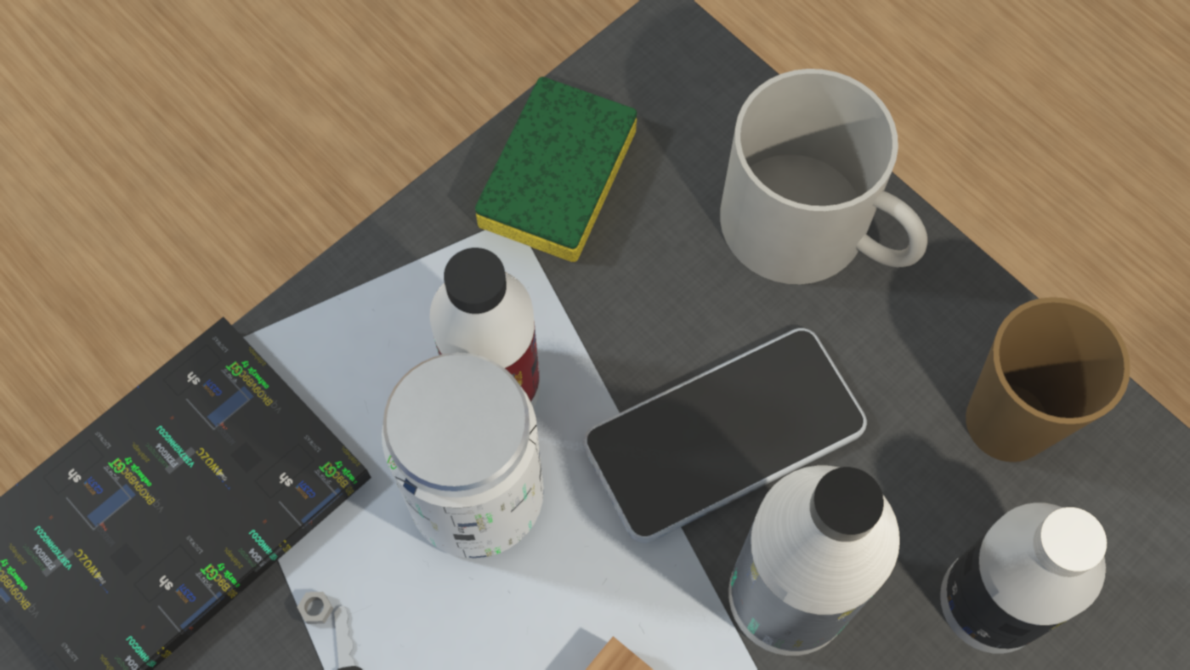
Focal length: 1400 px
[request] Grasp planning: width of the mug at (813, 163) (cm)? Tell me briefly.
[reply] Somewhere near 9.8 centimeters.
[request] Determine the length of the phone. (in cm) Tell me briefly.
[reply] 15.3 centimeters end to end.
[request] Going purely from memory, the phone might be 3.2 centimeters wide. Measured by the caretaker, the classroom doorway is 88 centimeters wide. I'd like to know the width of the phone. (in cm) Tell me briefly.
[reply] The phone: about 7.4 centimeters.
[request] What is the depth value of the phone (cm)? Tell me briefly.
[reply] Roughly 80.5 centimeters.
